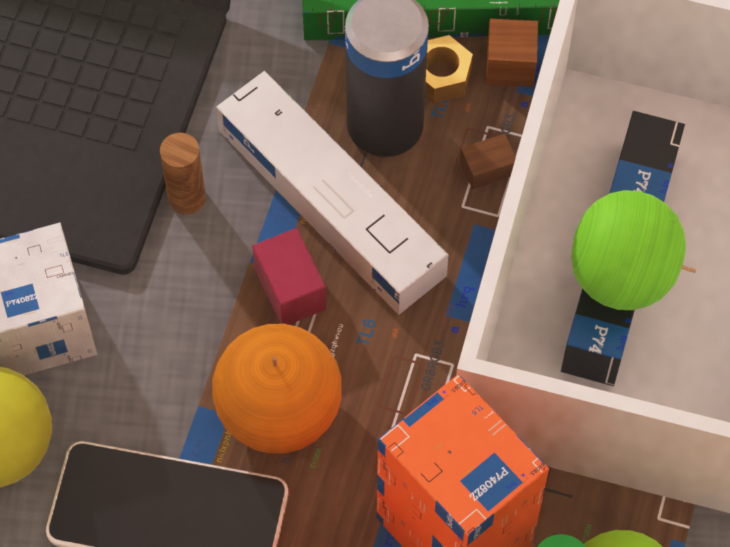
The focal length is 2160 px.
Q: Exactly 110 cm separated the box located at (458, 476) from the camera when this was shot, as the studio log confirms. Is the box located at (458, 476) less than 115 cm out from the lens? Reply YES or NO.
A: YES
